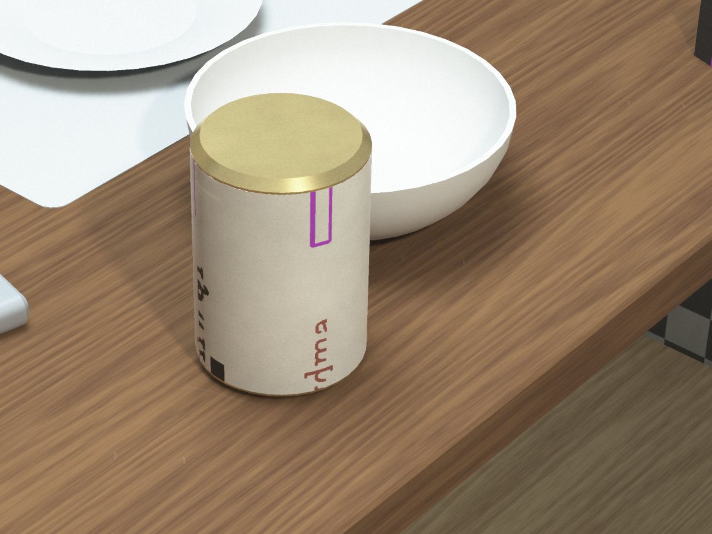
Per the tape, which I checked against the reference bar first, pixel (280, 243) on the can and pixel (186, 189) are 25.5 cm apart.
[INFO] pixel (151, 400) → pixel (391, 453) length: 14.2 cm.
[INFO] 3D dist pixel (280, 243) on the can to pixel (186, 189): 25.5 cm.
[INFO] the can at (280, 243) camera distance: 114.3 cm.
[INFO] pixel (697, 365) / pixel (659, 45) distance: 172.3 cm.
